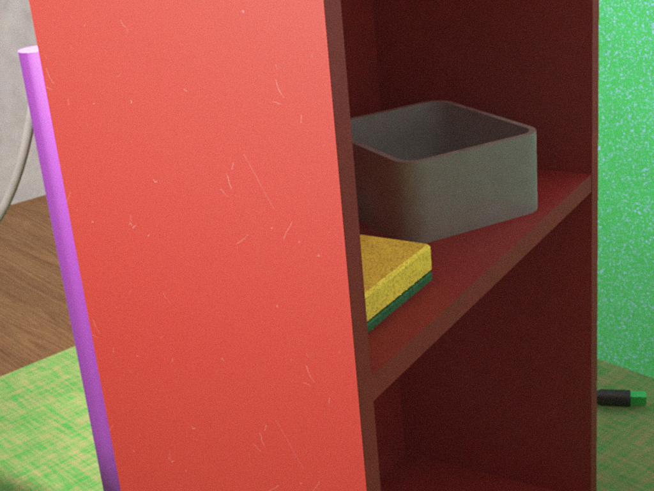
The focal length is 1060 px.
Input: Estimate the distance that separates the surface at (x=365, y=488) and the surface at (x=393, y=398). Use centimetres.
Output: Approximately 43.1 cm
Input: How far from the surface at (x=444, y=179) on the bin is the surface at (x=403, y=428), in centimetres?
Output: Approximately 37.6 cm
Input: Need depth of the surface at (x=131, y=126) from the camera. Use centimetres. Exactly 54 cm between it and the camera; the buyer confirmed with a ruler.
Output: 54 cm
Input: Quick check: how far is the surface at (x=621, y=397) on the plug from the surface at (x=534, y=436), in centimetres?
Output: Approximately 18.5 cm
